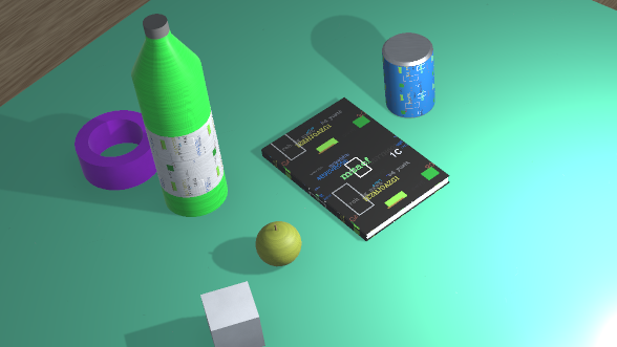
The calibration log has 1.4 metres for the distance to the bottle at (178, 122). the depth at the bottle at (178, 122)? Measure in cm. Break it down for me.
Distance ≈ 140.0 cm (from the question)
There's nothing to calculate: the depth is 140.0 cm.
